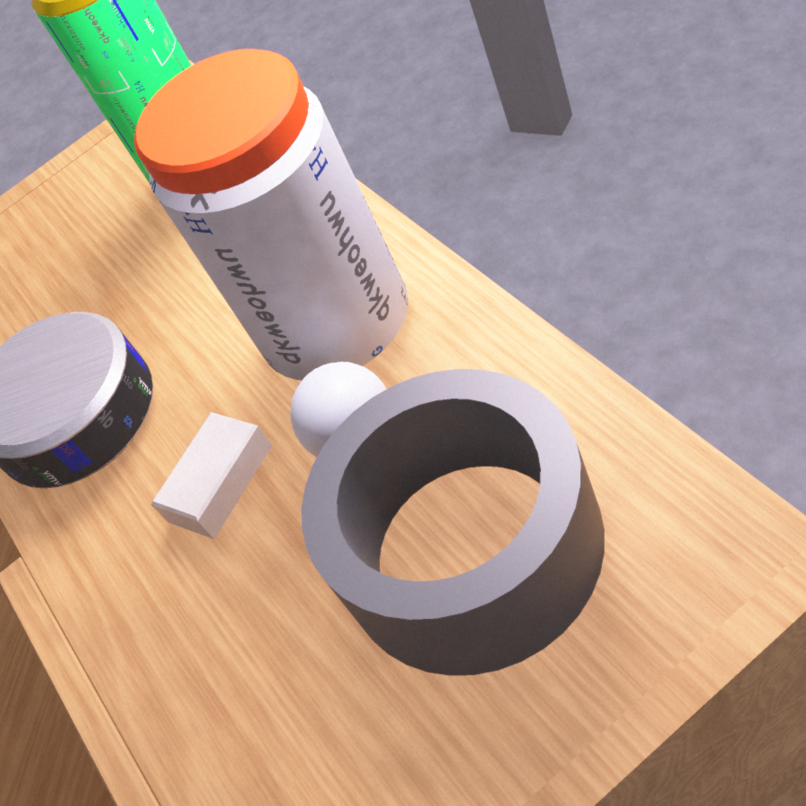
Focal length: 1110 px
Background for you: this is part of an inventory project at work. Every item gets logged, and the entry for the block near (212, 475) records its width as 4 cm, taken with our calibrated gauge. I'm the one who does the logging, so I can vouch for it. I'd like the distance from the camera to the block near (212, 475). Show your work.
True size ≈ 4.0 cm, as given
Edges: (183, 455), (242, 492)
Size in pixels = √((242 − 183)² + (492 − 455)²) = 70 px
Depth = focal length × true size / size in pixels = 1110 × 4.0 / 70 = 63.4 cm
